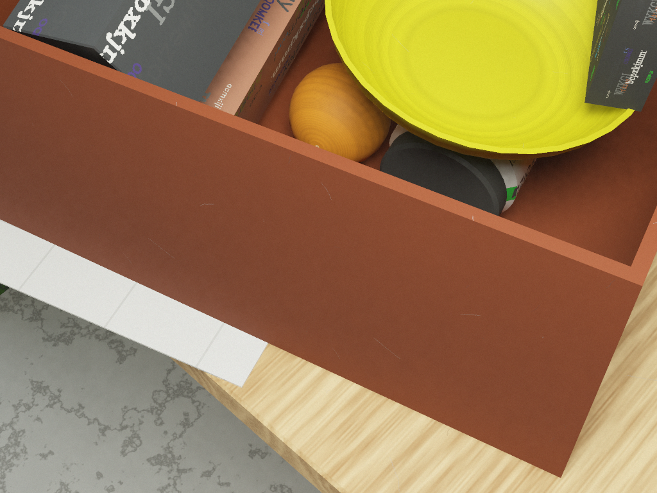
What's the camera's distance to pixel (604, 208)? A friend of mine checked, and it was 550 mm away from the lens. 550 mm
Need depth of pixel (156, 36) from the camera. About 418 mm
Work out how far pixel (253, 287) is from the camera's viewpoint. About 467 mm
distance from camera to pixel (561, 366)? About 384 mm
